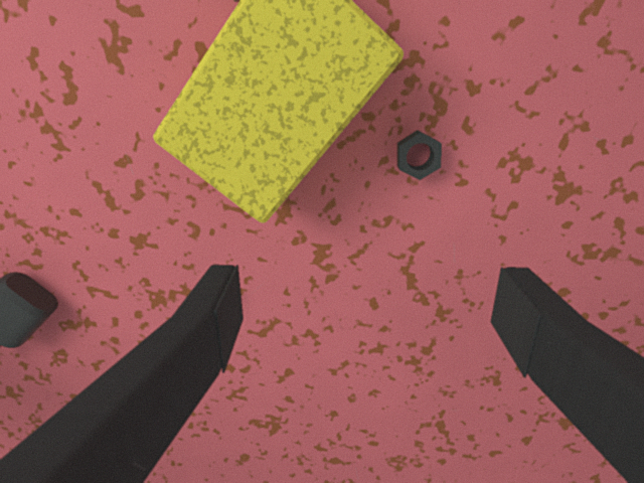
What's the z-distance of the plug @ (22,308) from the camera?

~22 cm

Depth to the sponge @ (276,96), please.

~15.5 cm

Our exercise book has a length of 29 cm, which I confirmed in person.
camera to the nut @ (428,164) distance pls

~19.5 cm

